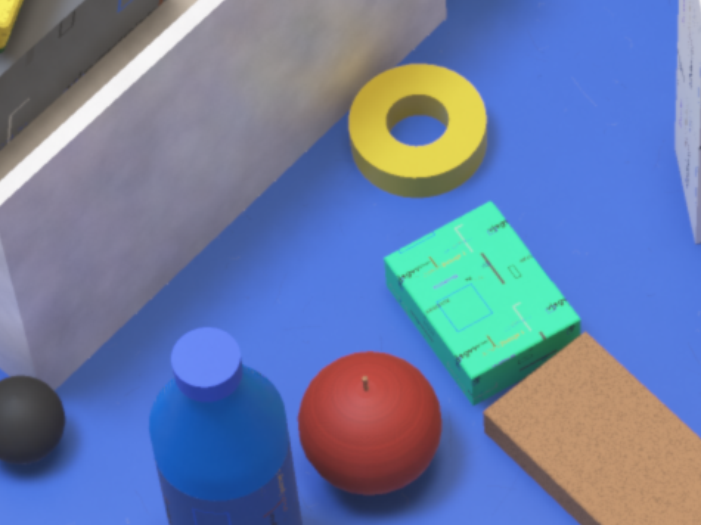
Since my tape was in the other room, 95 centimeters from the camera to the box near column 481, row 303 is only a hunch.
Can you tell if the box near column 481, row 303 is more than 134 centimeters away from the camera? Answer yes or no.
yes
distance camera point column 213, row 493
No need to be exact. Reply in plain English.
The distance between the lens and point column 213, row 493 is 162 centimeters.
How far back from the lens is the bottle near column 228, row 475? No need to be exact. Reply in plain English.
The bottle near column 228, row 475 is at a depth of 161 centimeters.
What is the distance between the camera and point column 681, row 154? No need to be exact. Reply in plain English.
In camera coordinates, point column 681, row 154 has a depth of 182 centimeters.
